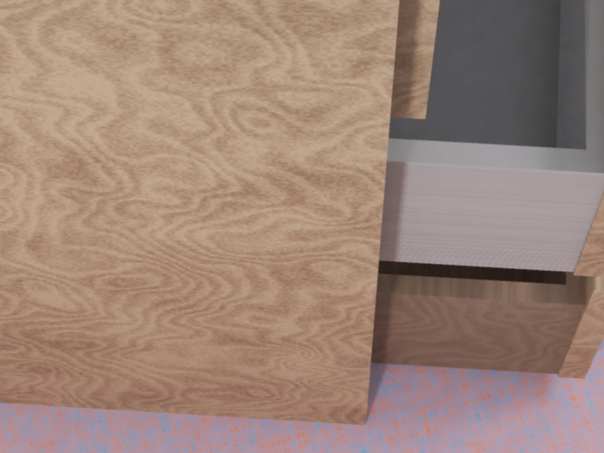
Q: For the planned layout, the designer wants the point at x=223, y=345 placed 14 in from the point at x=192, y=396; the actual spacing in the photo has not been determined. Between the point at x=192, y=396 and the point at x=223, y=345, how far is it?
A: 3.6 in
